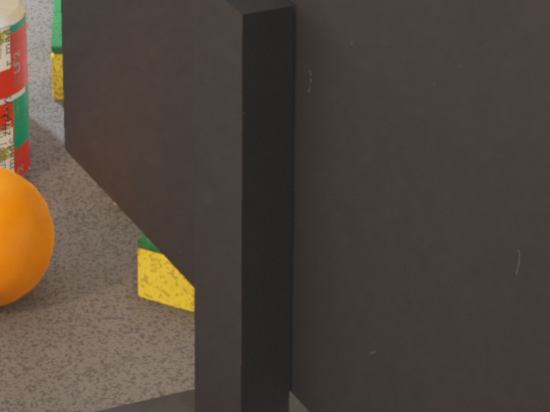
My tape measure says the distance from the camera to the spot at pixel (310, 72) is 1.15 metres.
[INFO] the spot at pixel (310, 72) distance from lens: 1.15 metres
